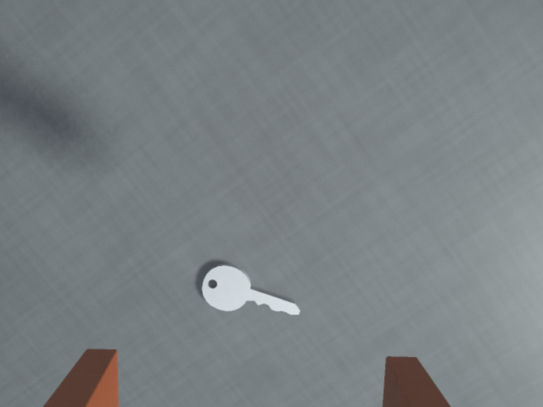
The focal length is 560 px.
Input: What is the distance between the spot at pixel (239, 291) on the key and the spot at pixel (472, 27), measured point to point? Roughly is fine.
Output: 0.13 m.
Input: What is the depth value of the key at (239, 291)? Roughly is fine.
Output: 0.23 m.
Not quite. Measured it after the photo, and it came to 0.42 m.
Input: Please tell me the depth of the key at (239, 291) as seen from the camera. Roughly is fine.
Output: 0.42 m.
